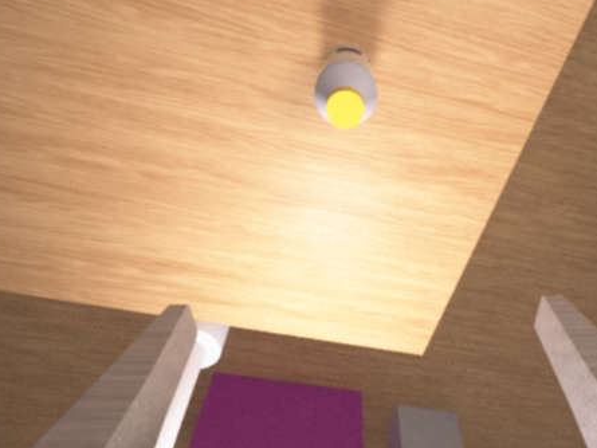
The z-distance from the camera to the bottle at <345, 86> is 30.5 centimeters.
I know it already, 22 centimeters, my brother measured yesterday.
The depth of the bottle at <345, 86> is 22 centimeters.
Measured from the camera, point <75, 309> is 143.4 centimeters away.
